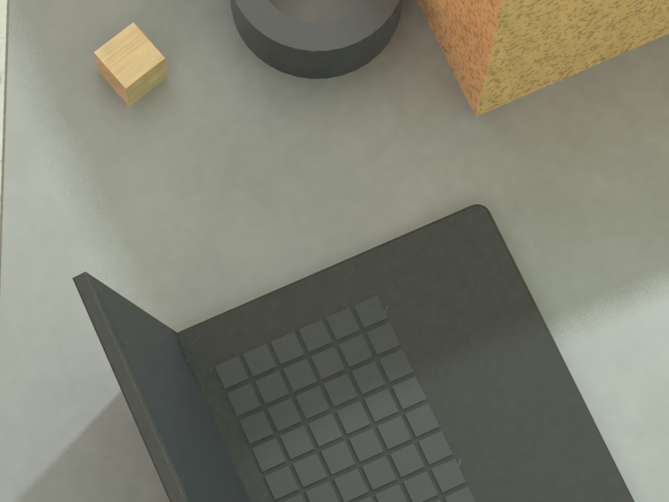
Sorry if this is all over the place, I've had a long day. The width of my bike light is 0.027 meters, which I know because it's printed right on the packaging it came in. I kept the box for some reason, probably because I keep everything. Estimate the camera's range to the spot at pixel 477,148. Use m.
1.38
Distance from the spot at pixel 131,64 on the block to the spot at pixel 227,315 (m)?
0.17
